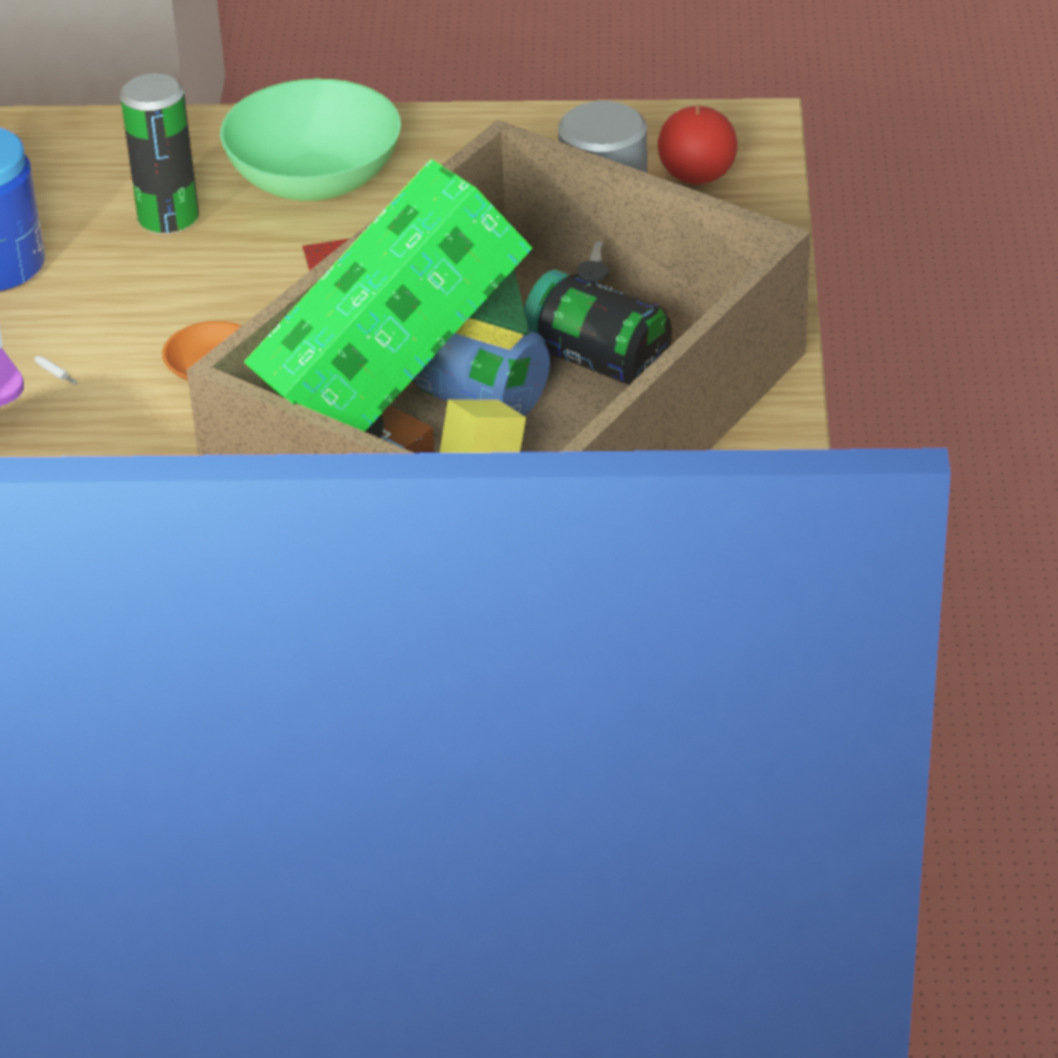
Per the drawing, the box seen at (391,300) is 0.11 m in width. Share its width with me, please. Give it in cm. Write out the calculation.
Real size ≈ 11.0 cm (as stated)
Answer: 11.0 cm
